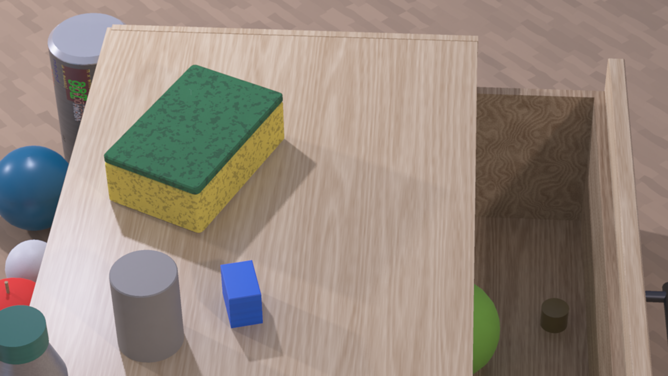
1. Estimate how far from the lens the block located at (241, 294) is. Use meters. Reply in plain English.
About 1.07 meters.
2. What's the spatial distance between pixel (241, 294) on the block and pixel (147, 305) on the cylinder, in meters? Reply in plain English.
Roughly 0.066 meters in a straight line.
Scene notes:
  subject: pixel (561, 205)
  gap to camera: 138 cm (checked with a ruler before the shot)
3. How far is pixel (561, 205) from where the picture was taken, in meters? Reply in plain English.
It's 1.38 meters away.
